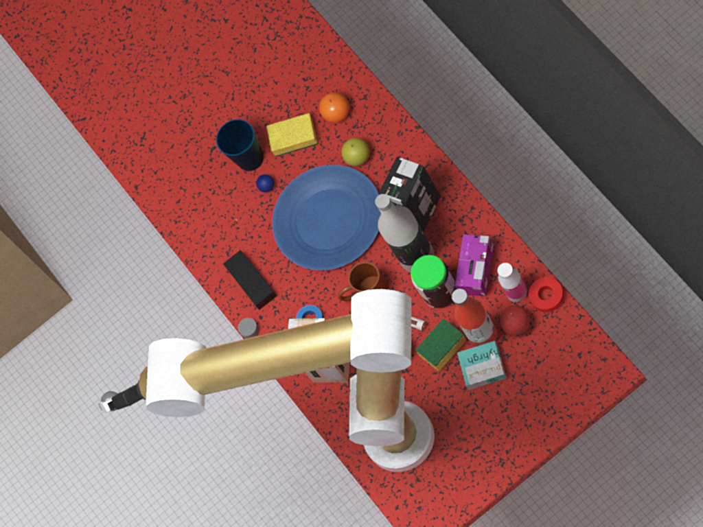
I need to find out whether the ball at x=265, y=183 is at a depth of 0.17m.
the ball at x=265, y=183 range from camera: 4.99m
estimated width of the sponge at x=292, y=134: 0.07m
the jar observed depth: 4.72m
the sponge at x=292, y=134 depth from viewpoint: 5.02m
